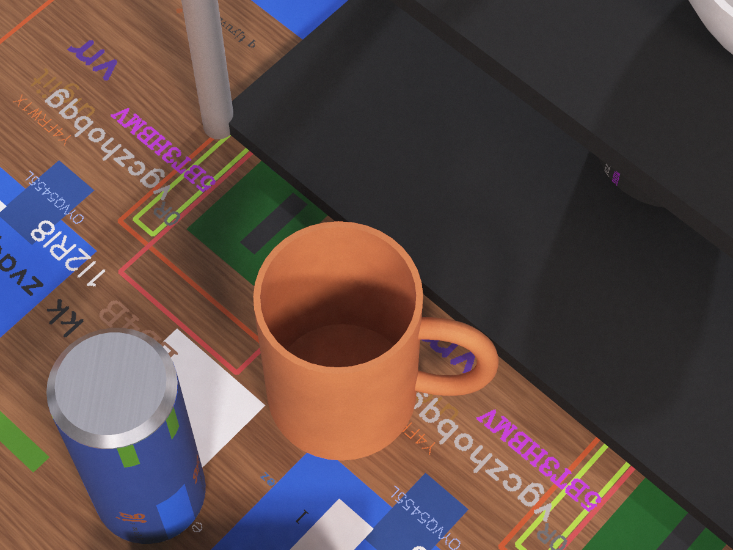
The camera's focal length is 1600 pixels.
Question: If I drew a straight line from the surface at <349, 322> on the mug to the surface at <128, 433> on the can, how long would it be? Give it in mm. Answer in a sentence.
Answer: Measured point to point, the surface at <349, 322> on the mug and the surface at <128, 433> on the can are 188 millimeters apart.

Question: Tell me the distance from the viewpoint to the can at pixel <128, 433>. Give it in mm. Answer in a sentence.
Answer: The can at pixel <128, 433> is at a depth of 636 millimeters.

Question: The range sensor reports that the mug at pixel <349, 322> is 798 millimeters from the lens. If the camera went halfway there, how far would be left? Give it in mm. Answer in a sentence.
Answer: Going by the figure you gave, it's 399 millimeters.

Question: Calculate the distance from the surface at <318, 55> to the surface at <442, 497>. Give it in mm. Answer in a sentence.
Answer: The direct distance between the surface at <318, 55> and the surface at <442, 497> works out to 254 millimeters.

